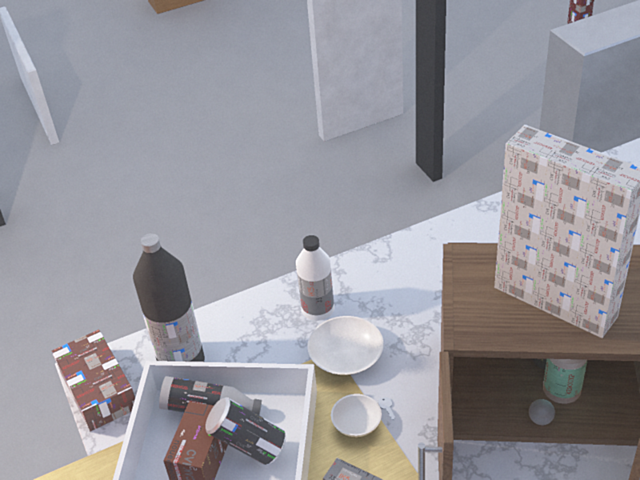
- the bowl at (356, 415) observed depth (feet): 5.5
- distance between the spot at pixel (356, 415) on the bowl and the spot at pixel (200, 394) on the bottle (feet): 0.9
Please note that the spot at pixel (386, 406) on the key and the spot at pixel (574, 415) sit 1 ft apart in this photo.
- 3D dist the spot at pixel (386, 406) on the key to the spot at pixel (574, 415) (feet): 1
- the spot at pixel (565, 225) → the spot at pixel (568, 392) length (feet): 1.2
